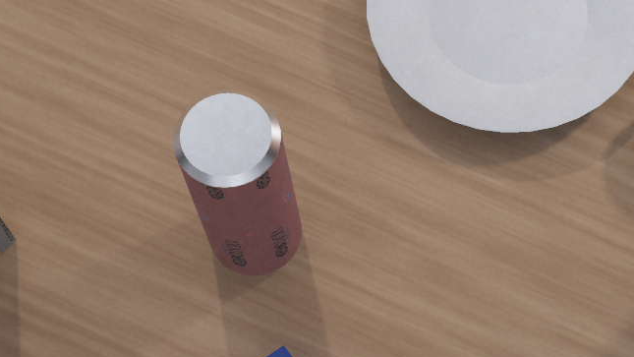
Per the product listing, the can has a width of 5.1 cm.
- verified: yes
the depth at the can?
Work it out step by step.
Real span ~ 5.1 cm (from the question)
Endpoints: (191, 195), (289, 170)
Span in pixels = sqrt((289 - 191)**2 + (195 - 170)**2) = 101 px
Focal length ~ 1480 px
Depth = focal length * real span / span in pixels = 1480 * 5.1 / 101 = 74.7 cm
